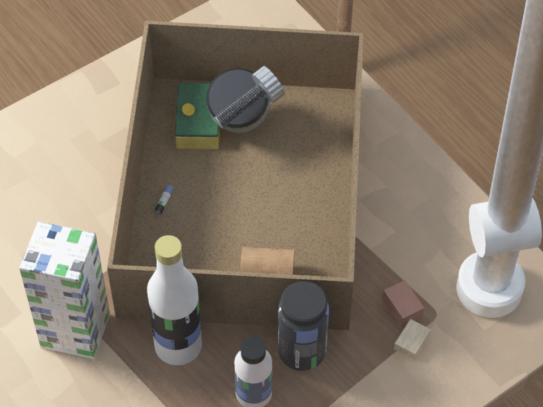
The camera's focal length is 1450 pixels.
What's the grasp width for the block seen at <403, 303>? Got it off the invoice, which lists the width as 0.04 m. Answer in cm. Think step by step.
Actual size = 4.0 cm (your figure)
No estimate is needed, so the answer is 4.0 cm.
